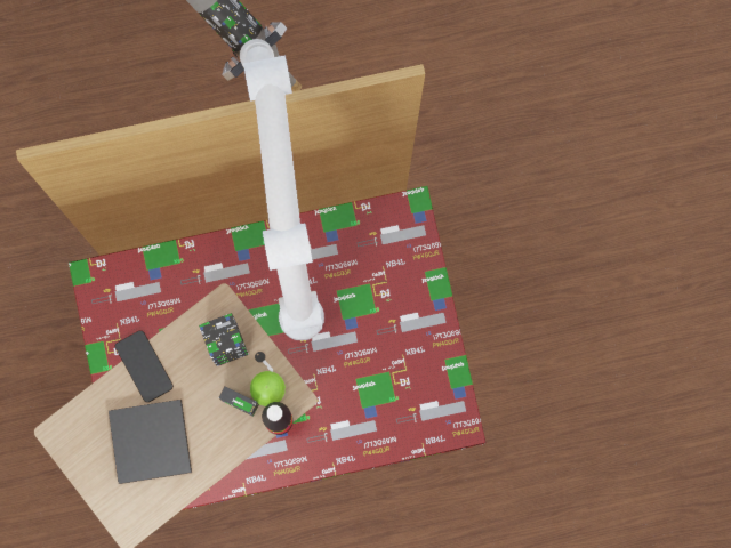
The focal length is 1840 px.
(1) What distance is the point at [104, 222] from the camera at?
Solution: The camera is 4.33 metres from the point at [104, 222].
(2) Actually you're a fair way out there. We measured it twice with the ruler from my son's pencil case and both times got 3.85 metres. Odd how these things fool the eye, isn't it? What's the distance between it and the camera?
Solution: The camera is 3.85 metres from the point at [104, 222].
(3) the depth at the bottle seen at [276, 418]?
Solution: Depth: 3.26 metres.
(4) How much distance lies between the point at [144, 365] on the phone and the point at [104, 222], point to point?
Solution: It comes to 0.49 metres.
